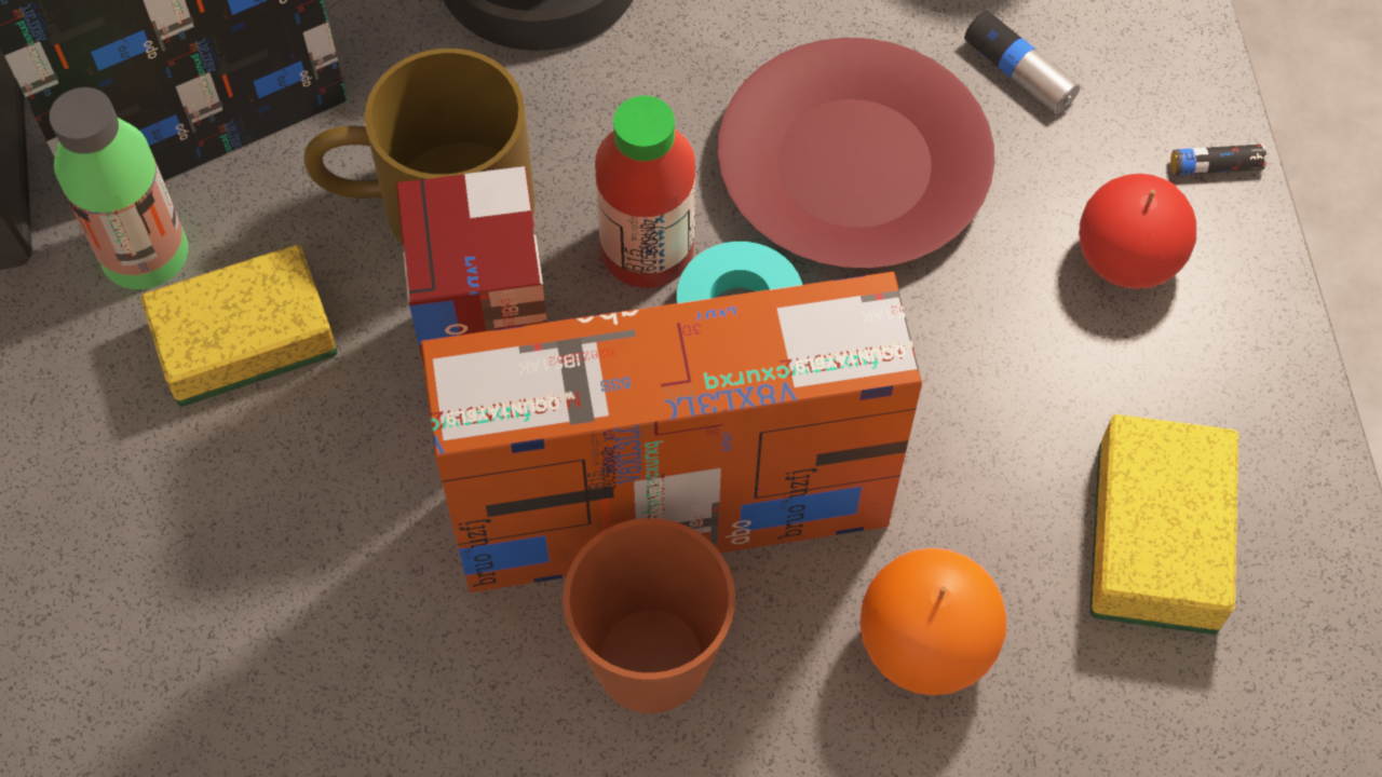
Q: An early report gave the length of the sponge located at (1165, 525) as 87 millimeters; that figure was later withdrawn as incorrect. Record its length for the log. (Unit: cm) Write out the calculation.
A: Distance from the camera ≈ 98.1 cm
Opposite edges: (1161, 627), (1172, 422)
Size in the image = √((1172 - 1161)² + (627 - 422)²) = 205 px
Focal length ≈ 1990 px
Real size = distance from the camera · size in the image / focal length = 98.1 · 205 / 1990 = 10.1 cm
